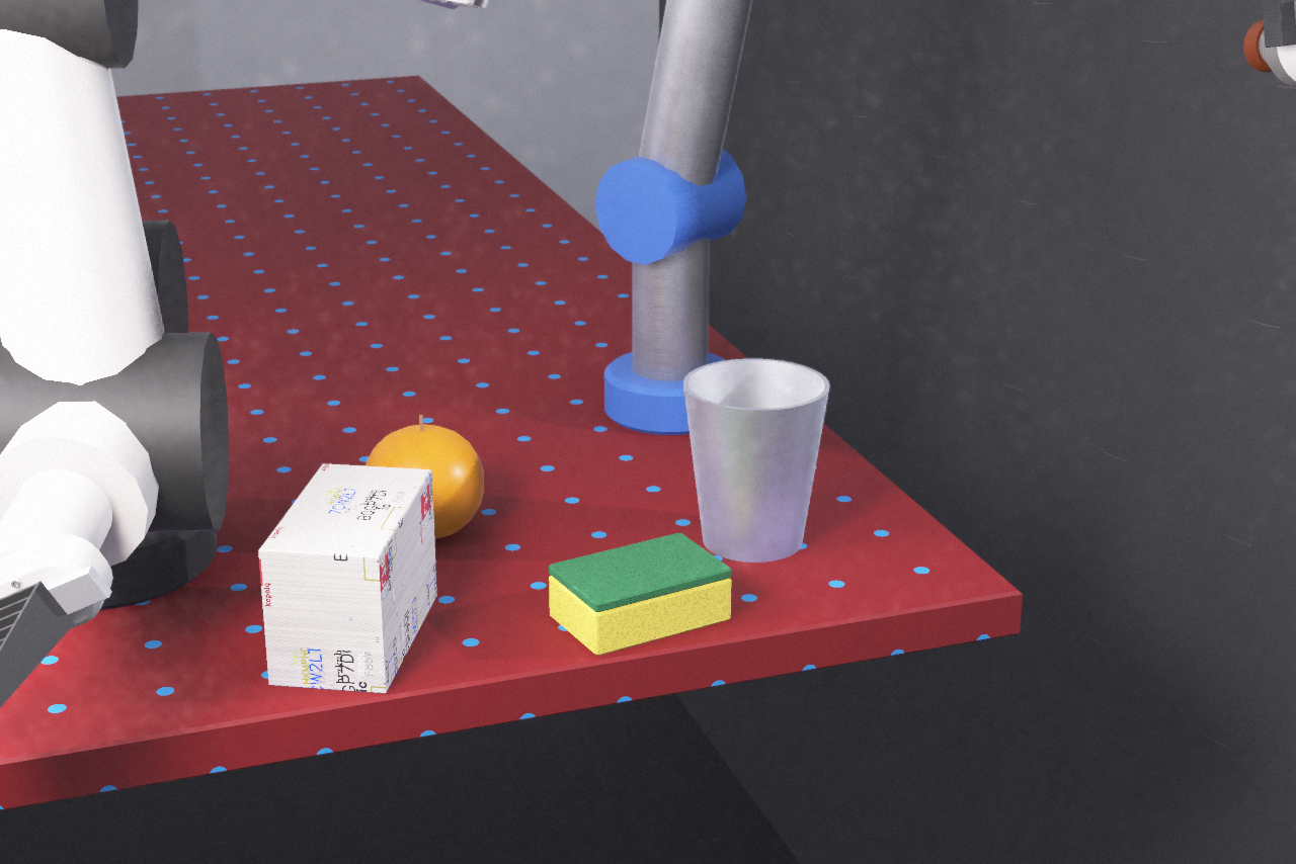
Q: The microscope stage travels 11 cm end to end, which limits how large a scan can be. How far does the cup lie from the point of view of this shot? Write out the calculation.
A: Physical size ≈ 7.5 cm
Endpoints: (693, 460), (816, 460)
Size in pixels = 816 - 693 = 123 px
Focal length ≈ 2010 px
Depth = focal length * physical size / size in pixels = 2010 * 7.5 / 123 = 122.6 cm
